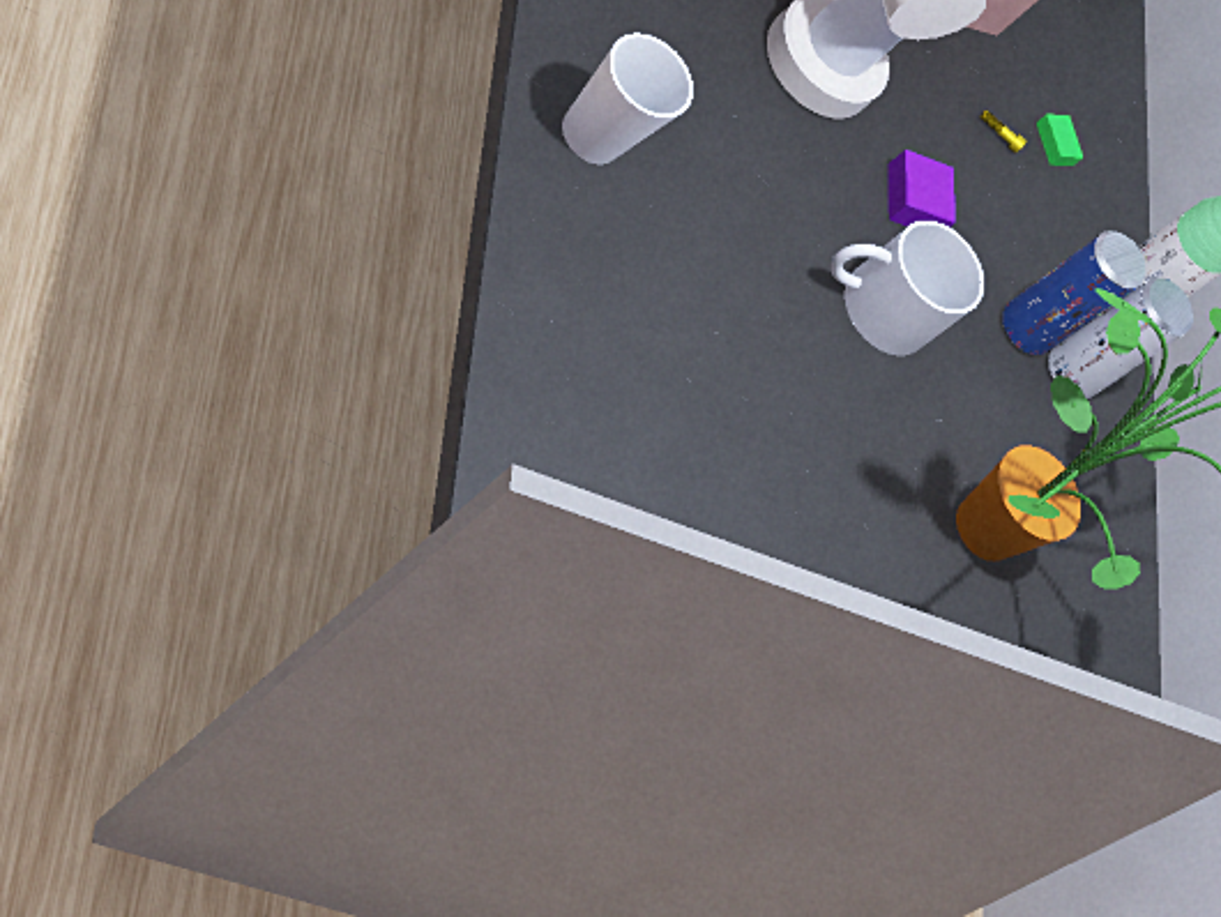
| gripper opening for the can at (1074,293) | 0.05 m. |
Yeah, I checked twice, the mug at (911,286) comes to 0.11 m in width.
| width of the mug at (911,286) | 0.11 m. |
